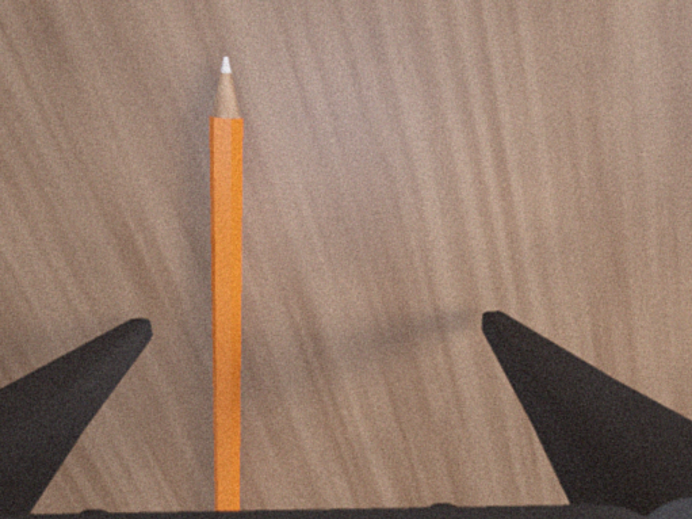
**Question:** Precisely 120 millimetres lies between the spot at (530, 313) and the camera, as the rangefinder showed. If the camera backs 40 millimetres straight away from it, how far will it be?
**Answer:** 160 millimetres.

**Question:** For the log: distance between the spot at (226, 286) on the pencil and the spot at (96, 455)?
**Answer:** 70 millimetres.

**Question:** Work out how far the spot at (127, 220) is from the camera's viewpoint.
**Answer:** 113 millimetres.

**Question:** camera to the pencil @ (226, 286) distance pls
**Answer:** 111 millimetres.

